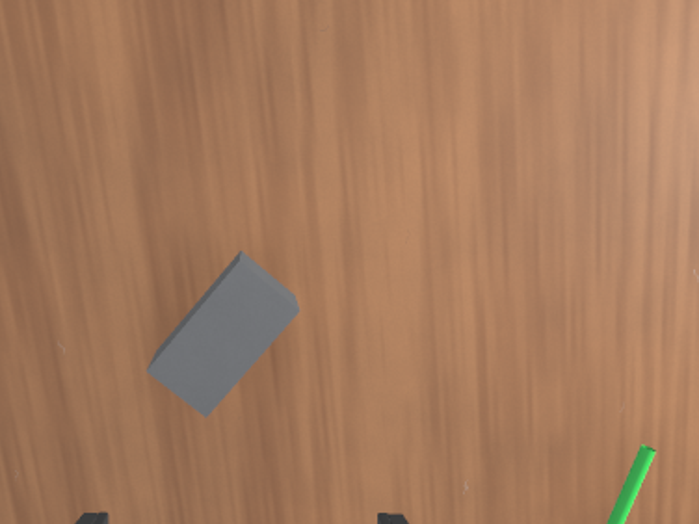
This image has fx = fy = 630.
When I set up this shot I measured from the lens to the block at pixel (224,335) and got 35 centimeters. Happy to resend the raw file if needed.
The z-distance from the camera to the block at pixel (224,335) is 35 centimeters.
